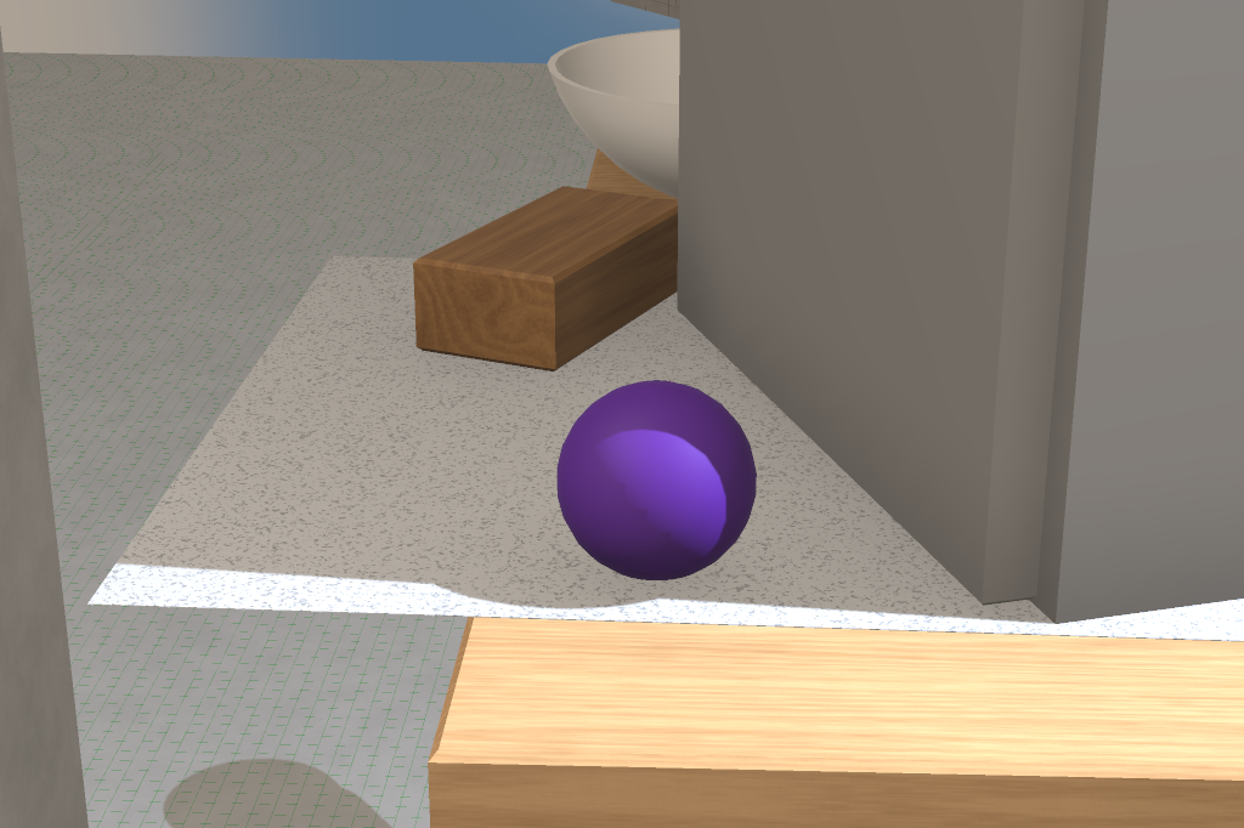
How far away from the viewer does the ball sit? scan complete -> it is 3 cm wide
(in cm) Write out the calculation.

True size: about 3.0 cm (given)
Edges: (558, 480), (756, 480)
Size in the image = 756 - 558 = 198 px
Focal length: about 2250 px
Depth = focal length * true size / size in the image = 2250 * 3.0 / 198 = 34.1 cm
